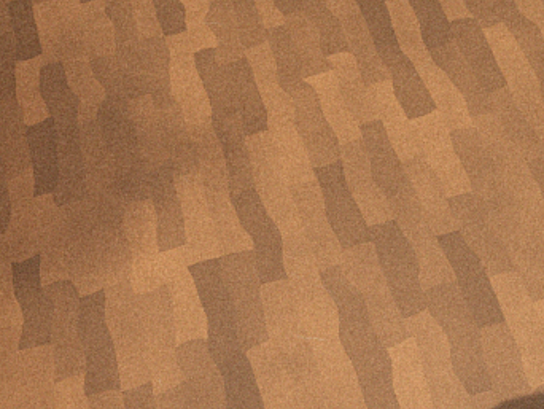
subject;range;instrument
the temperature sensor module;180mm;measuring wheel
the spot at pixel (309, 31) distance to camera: 412mm.
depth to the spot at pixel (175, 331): 340mm.
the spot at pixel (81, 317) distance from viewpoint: 350mm.
